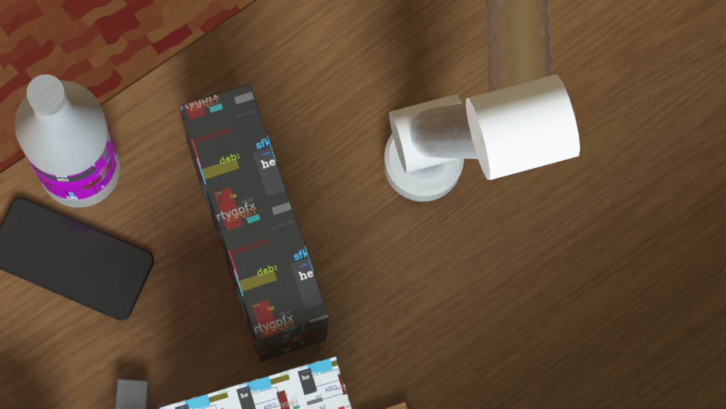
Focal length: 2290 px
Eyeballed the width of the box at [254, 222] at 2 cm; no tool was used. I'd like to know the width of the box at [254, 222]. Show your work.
Depth ≈ 195.8 cm
Edge pixels: (217, 234), (292, 209)
Apparent size = sqrt((292 - 217)^2 + (234 - 209)^2) = 79 px
True size = depth * apparent size / focal length = 195.8 * 79 / 2290 = 6.8 cm
